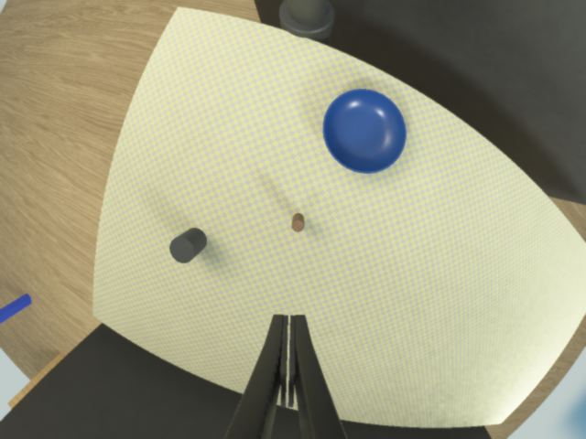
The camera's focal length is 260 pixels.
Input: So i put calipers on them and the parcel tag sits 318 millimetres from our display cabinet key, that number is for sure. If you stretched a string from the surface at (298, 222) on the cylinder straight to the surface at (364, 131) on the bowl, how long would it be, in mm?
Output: 175 millimeters
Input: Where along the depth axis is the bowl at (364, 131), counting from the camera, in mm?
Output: 371 millimeters
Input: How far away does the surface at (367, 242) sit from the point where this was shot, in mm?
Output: 413 millimeters
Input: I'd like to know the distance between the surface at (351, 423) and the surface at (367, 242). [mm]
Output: 591 millimeters
